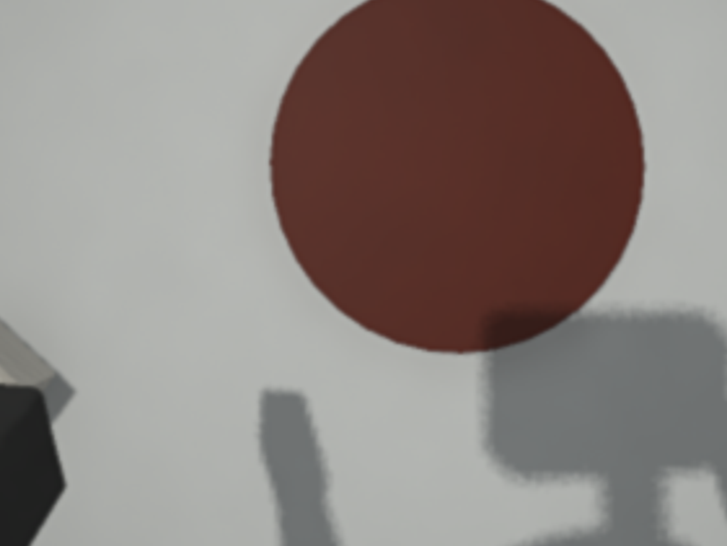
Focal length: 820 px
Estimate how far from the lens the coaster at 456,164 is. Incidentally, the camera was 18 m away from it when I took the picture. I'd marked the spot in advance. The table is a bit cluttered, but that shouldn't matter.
18 m can't be right. It looks like about 18.2 centimeters.
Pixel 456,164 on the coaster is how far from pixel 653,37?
5.9 centimeters.
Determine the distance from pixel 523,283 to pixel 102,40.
11.5 centimeters.
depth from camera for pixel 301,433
19.1 centimeters.
